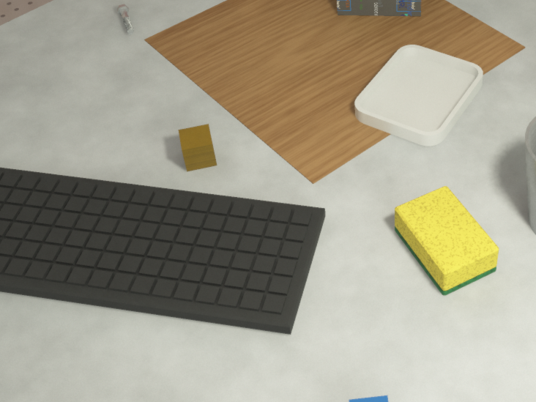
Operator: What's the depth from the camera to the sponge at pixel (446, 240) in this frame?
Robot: 722 mm
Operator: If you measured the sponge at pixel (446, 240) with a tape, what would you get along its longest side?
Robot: 89 mm
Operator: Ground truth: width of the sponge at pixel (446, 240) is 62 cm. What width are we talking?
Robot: I think there's been a mix-up: it looks like 62 mm, not 62 cm.
